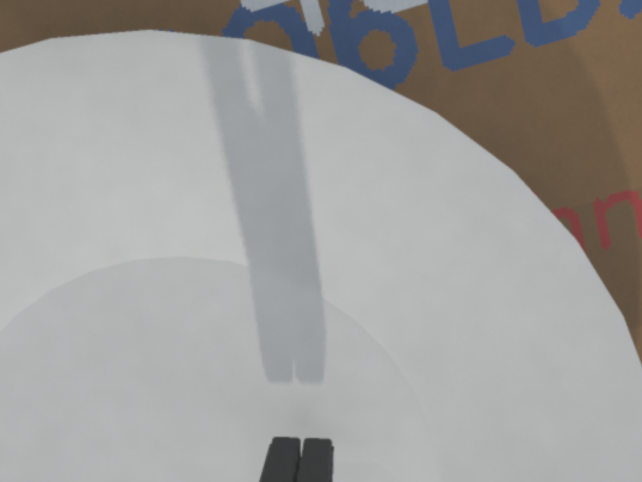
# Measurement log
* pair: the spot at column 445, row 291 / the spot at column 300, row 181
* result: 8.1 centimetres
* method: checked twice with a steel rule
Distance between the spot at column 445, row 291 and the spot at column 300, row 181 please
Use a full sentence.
The straight-line distance between the spot at column 445, row 291 and the spot at column 300, row 181 is 8.1 centimetres.

